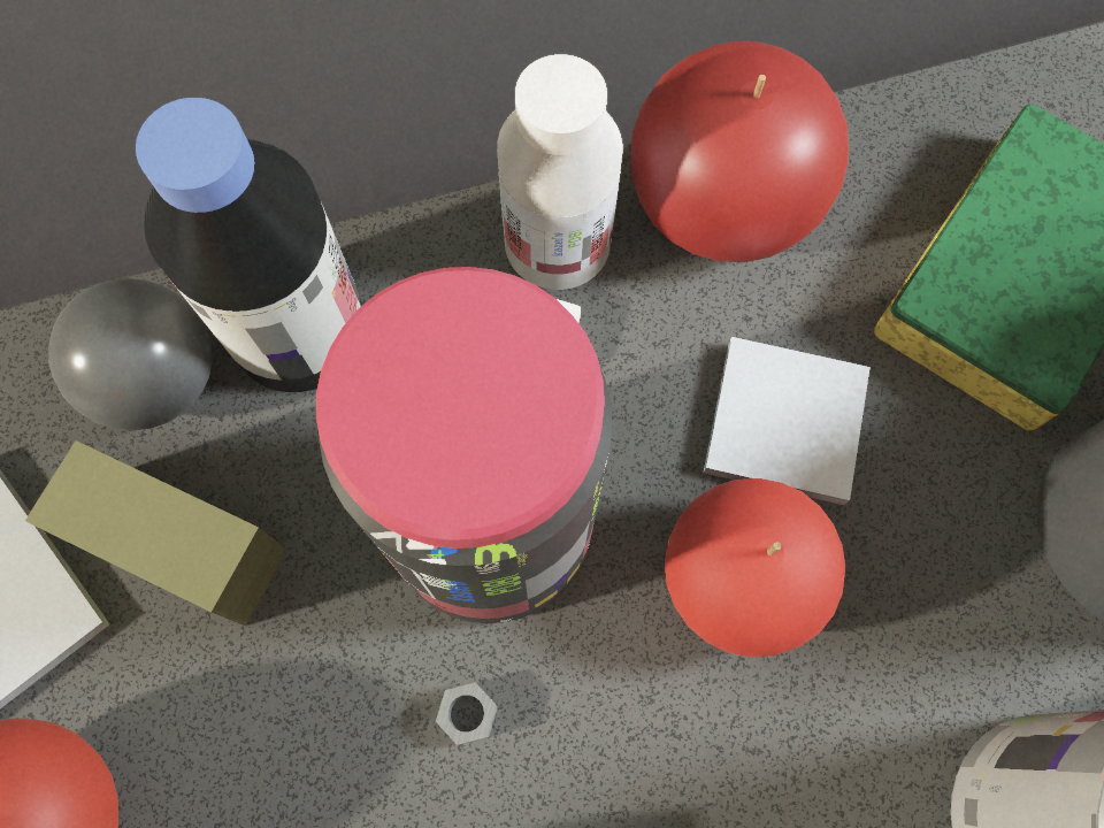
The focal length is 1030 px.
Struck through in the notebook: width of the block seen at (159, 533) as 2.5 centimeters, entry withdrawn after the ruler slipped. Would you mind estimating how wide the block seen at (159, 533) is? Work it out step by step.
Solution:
Depth ≈ 35.3 cm
Edge pixels: (136, 575), (178, 489)
Span in pixels = √((178 − 136)² + (575 − 489)²) = 96 px
Physical span = depth × span in pixels ÷ focal length = 35.3 × 96 ÷ 1030 = 3.3 cm
